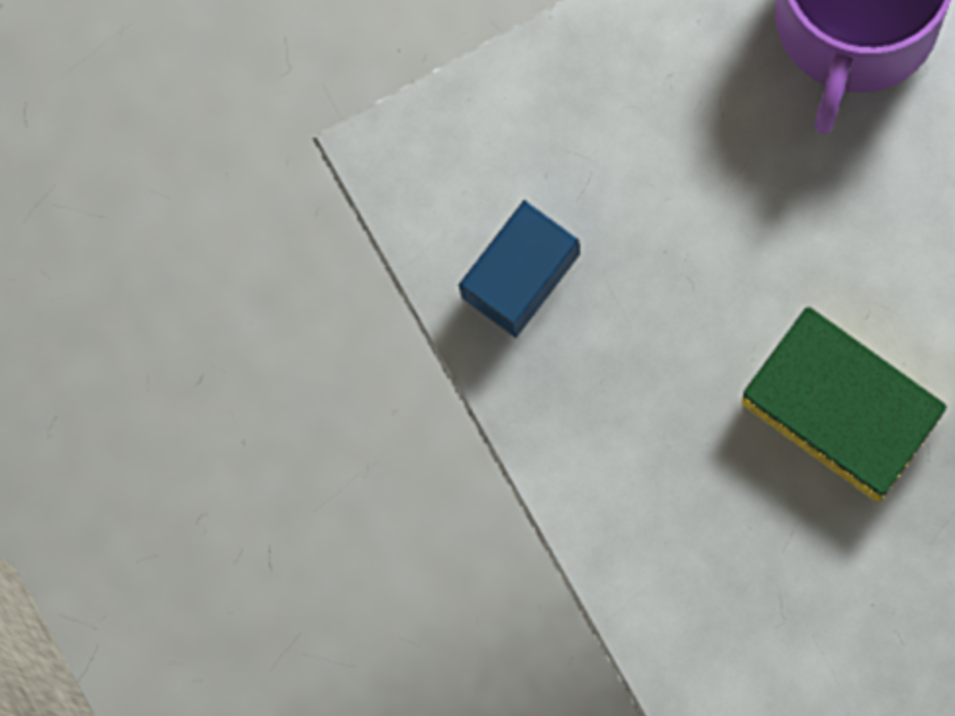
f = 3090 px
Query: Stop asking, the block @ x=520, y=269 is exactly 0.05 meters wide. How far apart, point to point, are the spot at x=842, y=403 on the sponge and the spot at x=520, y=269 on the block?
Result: about 0.22 meters
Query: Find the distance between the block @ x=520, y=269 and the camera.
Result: about 1.96 meters
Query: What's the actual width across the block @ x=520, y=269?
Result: 0.05 meters
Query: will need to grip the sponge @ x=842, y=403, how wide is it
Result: about 0.08 meters
